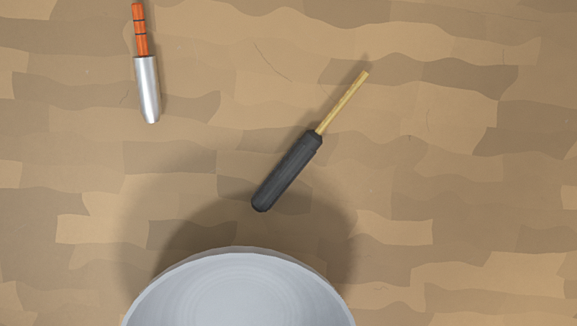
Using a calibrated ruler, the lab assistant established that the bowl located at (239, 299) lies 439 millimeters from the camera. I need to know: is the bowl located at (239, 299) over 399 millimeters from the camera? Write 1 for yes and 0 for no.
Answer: 1
